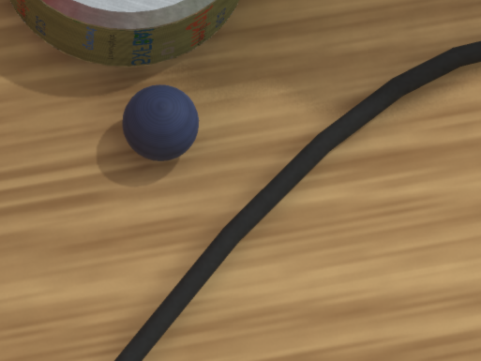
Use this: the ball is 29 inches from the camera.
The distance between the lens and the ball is 29 inches.
